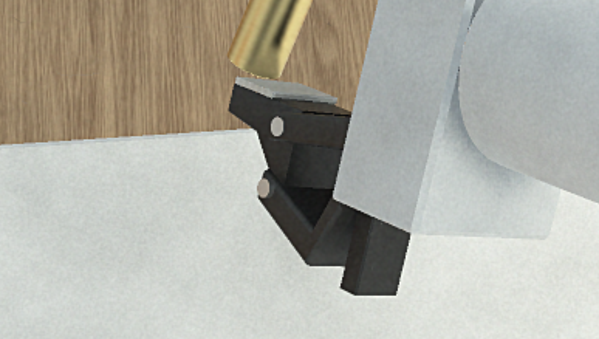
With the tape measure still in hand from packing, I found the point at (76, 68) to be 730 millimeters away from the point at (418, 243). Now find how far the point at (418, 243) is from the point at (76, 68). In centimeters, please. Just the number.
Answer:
73
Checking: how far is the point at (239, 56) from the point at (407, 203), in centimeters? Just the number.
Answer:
6.5
